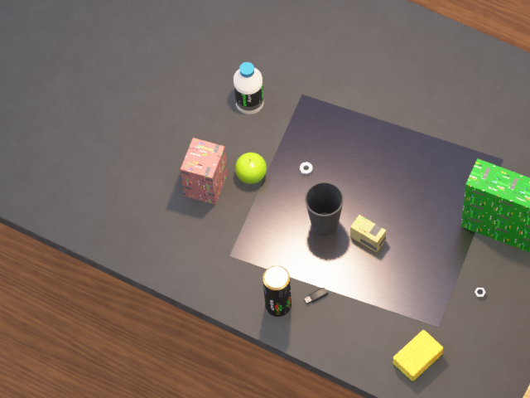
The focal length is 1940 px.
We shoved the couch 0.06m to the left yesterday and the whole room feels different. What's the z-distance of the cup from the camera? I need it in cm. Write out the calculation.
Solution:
Real size ≈ 6.9 cm
Edge pixels: (307, 208), (341, 208)
Apparent size = 341 - 307 = 34 px
Depth = focal length · real size / apparent size = 1940 · 6.9 / 34 = 393.7 cm
